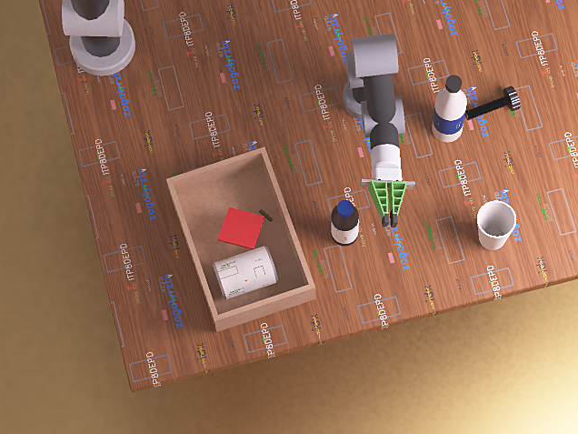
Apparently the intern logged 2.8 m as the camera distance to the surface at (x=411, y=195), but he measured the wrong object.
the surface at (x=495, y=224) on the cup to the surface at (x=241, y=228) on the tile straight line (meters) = 0.5
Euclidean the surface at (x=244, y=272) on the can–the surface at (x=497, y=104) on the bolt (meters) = 0.6
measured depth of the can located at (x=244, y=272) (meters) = 3.6
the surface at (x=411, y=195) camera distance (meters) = 3.8
